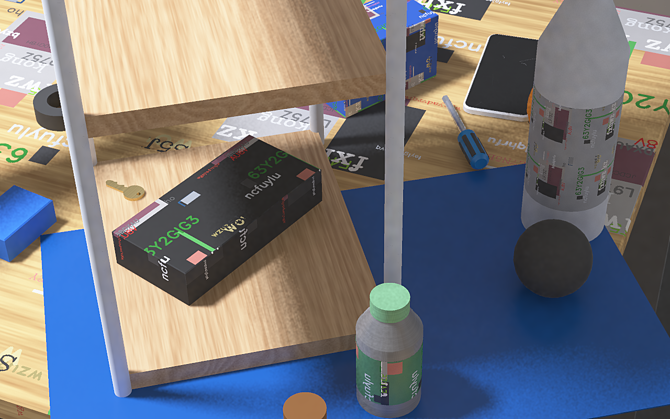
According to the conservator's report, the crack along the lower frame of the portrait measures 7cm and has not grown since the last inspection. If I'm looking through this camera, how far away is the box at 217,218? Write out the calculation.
Real span: about 18.0 cm
Edges: (140, 276), (292, 156)
Span in pixels = sqrt((292 - 140)^2 + (276 - 156)^2) = 194 px
Focal length: about 1300 px
Distance from the camera = focal length * real span / span in pixels = 1300 * 18.0 / 194 = 120.6 cm
